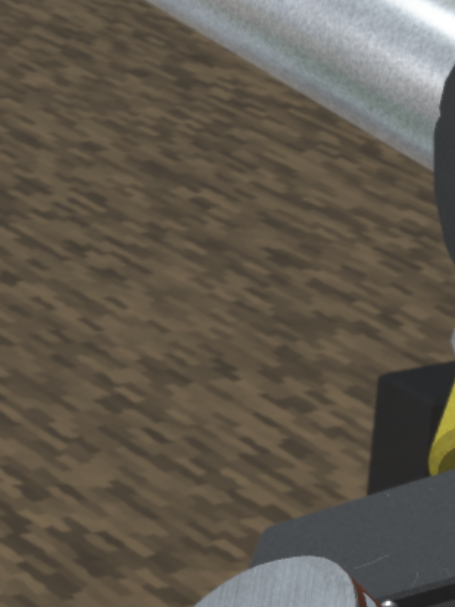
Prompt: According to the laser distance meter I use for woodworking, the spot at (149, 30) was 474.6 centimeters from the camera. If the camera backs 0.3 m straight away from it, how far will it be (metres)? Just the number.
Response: 5.046

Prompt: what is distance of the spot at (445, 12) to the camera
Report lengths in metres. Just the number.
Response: 0.84

